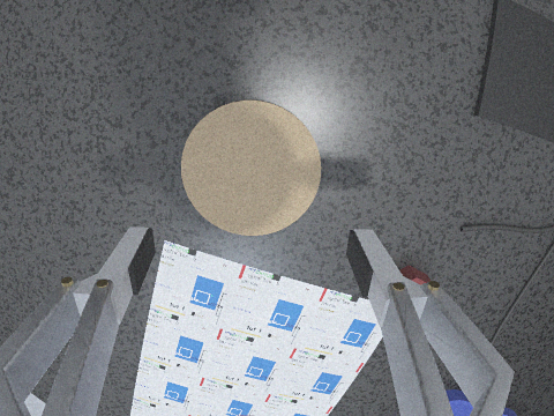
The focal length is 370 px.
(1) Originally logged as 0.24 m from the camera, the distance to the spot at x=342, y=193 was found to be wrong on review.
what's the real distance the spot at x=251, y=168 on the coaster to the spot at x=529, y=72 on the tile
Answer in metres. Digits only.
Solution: 0.23
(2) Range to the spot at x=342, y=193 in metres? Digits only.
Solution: 0.271
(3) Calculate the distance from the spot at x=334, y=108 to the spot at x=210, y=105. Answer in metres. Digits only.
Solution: 0.085
